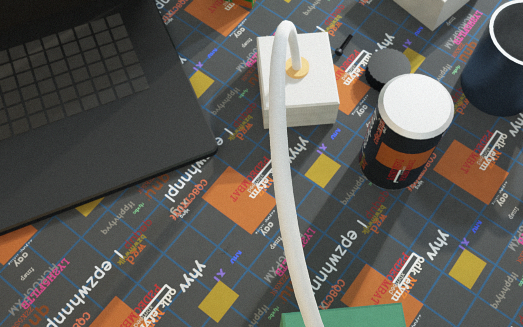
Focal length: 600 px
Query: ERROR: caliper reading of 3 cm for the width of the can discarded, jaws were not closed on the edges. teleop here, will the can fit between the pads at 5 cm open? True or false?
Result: False
